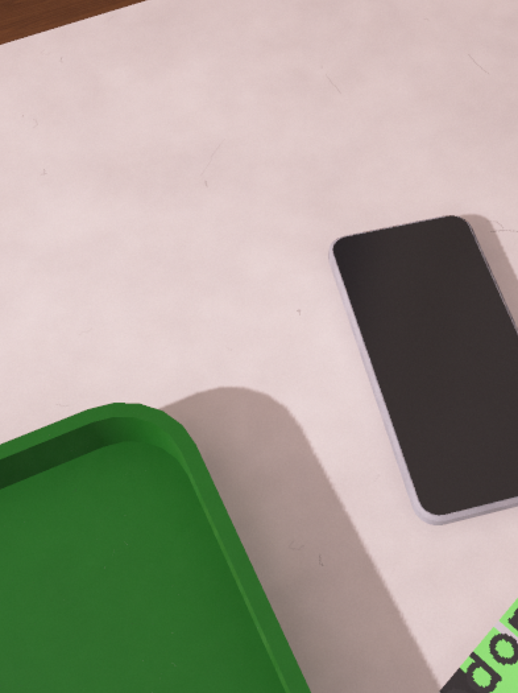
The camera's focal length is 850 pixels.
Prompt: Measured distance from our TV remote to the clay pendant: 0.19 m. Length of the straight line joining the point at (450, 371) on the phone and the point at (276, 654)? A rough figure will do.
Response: Just about 0.15 m.

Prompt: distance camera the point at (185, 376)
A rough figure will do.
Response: 0.38 m.

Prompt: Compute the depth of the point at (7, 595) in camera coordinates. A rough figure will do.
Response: 0.33 m.

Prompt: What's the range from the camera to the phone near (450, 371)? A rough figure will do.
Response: I'd estimate 0.37 m.

